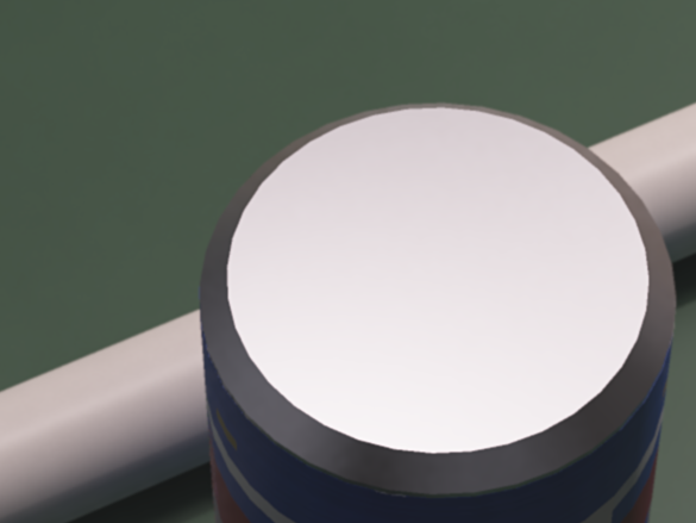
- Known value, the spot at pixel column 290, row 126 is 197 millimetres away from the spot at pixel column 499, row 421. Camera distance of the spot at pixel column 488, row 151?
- 483 millimetres
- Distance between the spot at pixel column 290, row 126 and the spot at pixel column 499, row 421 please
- 197 millimetres
